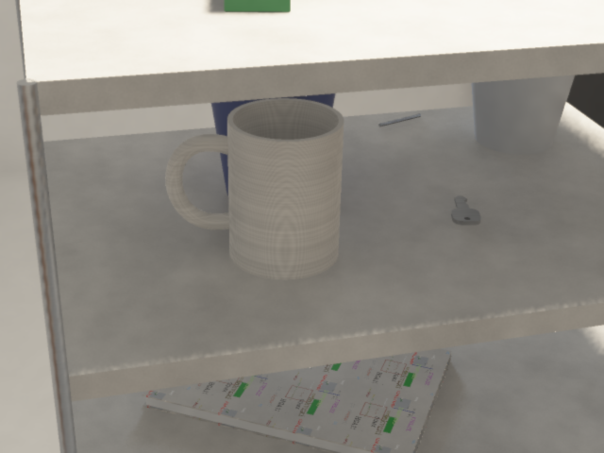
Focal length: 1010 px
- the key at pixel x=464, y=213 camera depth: 65.7 centimeters
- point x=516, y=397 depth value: 73.9 centimeters
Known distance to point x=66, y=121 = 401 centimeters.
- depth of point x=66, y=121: 401 centimeters
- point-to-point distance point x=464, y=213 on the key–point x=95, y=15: 27.4 centimeters
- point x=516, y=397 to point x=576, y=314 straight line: 18.8 centimeters
